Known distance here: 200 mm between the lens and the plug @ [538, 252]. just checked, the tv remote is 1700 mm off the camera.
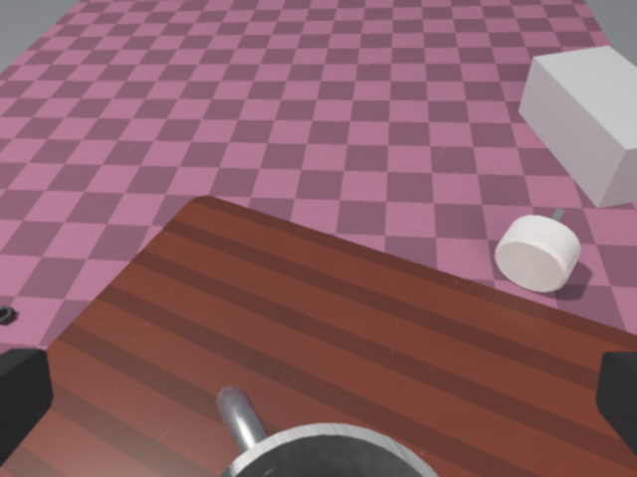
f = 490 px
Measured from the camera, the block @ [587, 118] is 246 mm away.
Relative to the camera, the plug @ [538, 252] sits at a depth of 200 mm.
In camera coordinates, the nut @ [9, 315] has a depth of 223 mm.
